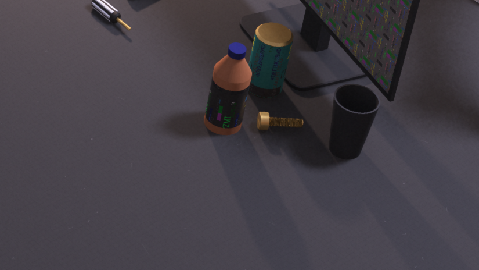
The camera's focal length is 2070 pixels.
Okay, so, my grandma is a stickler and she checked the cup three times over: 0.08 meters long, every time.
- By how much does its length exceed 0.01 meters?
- 0.07 meters.
